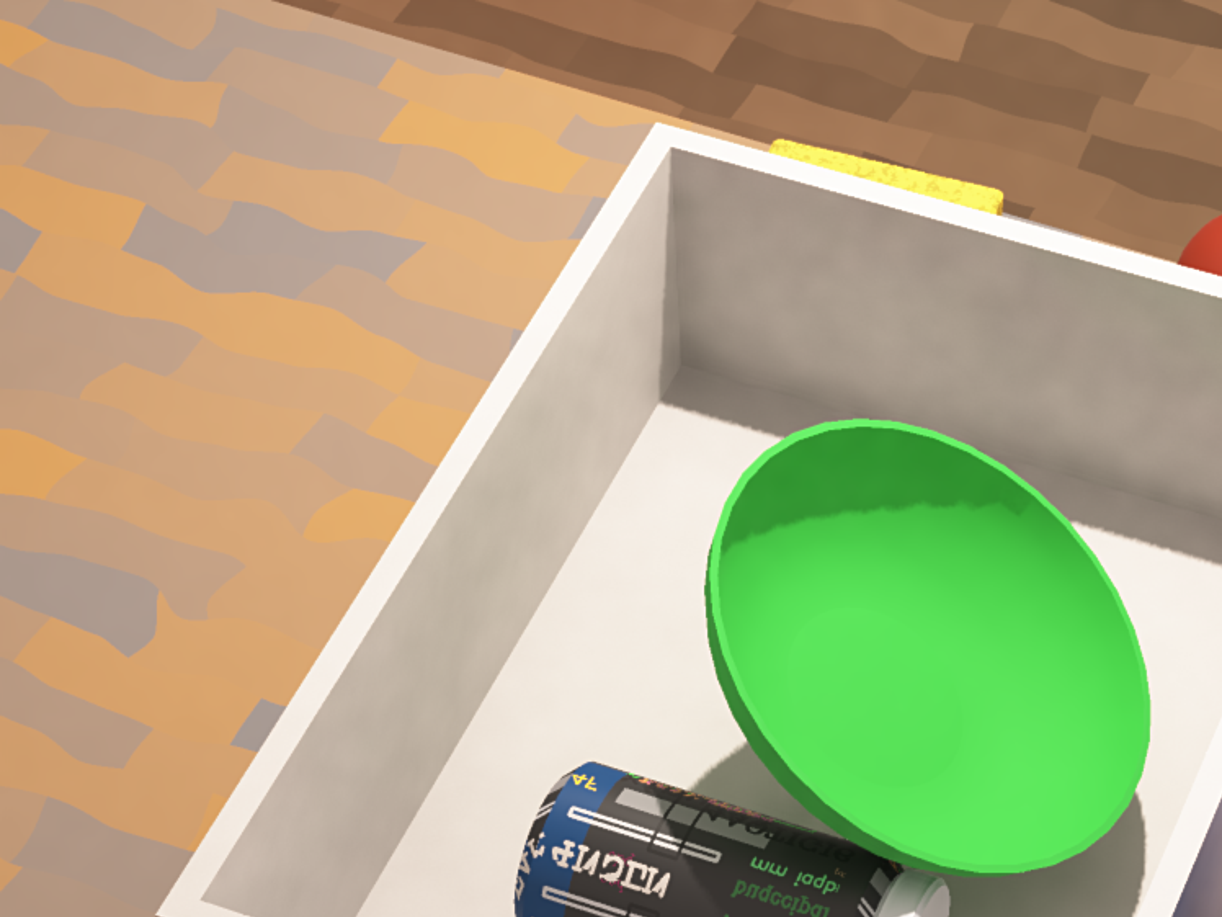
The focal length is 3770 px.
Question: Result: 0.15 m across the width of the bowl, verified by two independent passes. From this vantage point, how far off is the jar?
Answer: That's 1.07 m.

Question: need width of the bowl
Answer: 0.15 m wide.

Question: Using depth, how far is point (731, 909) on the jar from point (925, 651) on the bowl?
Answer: 0.12 m

